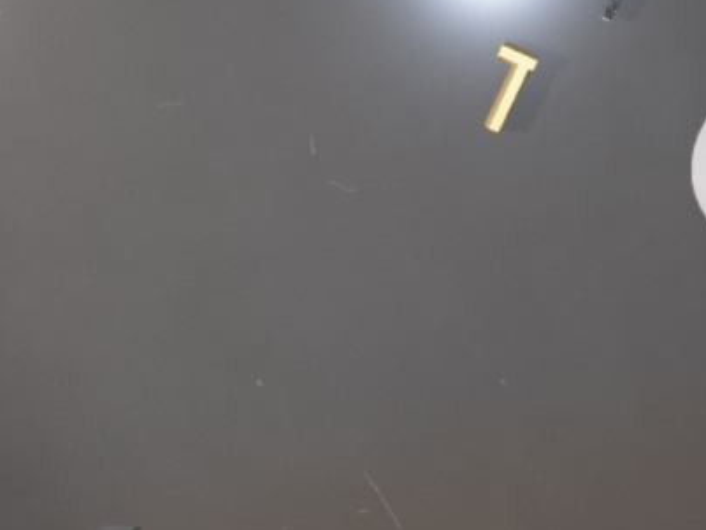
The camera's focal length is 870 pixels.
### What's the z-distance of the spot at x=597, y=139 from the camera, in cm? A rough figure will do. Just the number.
39

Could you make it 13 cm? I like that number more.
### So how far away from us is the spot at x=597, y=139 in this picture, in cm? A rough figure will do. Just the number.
39

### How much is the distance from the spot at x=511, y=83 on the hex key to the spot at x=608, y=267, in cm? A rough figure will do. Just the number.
10

